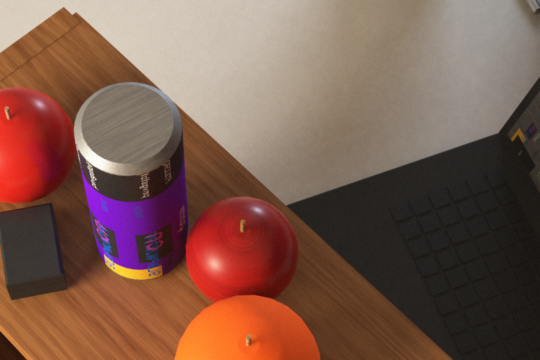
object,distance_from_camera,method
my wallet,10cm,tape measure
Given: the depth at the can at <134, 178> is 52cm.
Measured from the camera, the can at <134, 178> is 52cm away.
